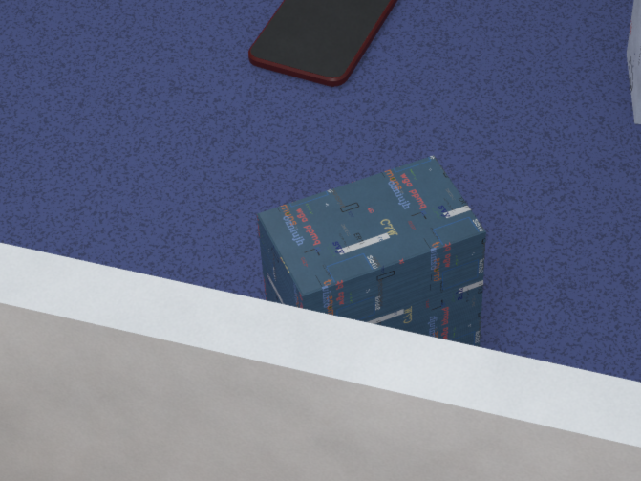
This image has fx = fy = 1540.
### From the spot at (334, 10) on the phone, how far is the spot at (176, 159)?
17.6 centimetres

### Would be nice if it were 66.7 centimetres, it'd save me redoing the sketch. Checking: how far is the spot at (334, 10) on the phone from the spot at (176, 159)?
17.6 centimetres

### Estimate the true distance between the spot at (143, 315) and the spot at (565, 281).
56.5 centimetres

